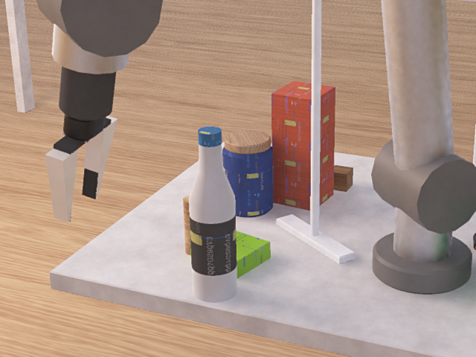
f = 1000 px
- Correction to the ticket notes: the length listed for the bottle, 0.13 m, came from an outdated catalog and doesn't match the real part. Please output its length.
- 0.24 m
